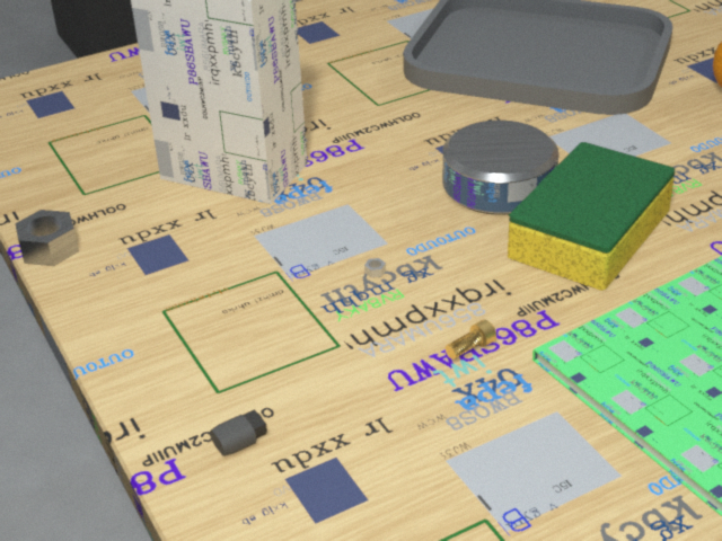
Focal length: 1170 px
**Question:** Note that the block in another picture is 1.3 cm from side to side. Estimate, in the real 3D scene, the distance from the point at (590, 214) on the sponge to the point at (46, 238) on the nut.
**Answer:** Approx. 37.2 cm.

